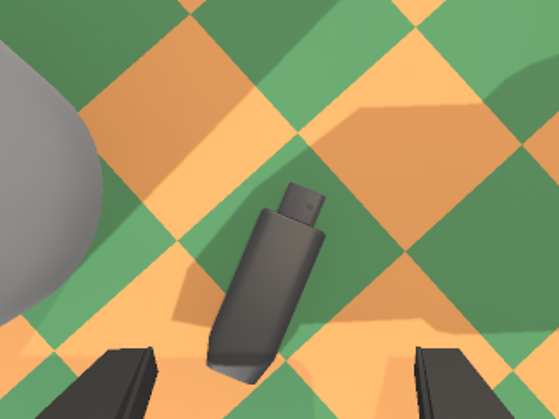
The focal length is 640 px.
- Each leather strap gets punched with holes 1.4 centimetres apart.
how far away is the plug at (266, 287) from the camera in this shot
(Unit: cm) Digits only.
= 12.9
